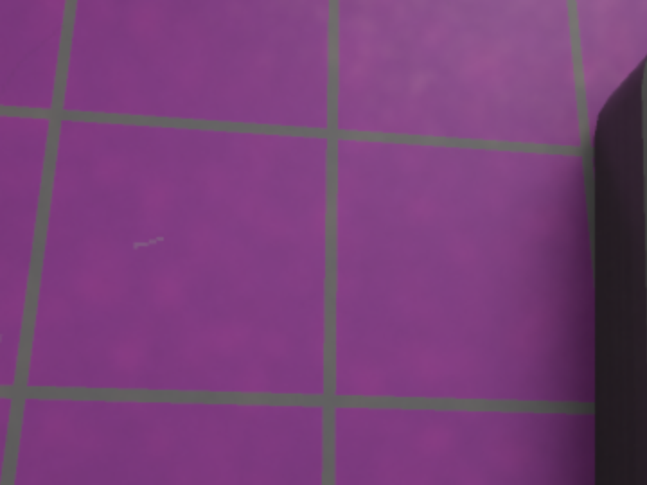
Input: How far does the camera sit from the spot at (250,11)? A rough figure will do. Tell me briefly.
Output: 6 in or so.
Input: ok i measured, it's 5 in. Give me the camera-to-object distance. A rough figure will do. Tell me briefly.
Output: The stated value is 5 in.
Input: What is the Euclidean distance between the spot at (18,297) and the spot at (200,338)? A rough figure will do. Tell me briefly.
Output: 1 in
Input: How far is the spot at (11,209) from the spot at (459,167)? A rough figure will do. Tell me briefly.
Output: 3 in
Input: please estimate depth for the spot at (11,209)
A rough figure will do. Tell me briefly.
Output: Depth: 4 in.
